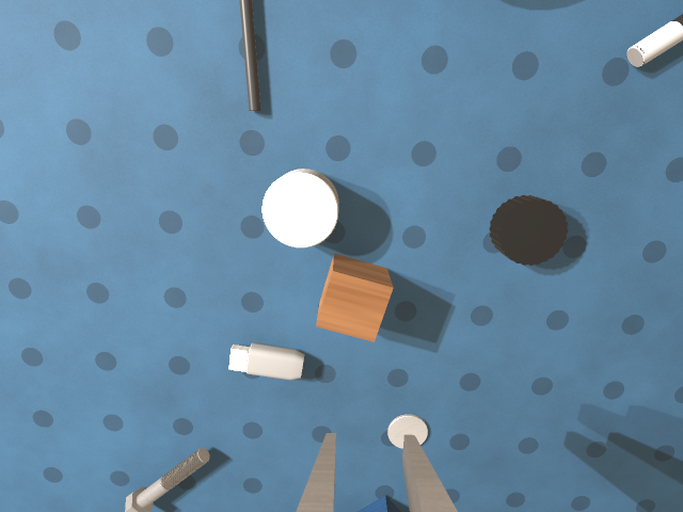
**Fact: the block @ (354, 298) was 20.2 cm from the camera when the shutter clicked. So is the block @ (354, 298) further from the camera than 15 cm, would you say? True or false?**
true

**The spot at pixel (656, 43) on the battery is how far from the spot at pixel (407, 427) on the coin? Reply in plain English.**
Straight line: 24.4 cm.

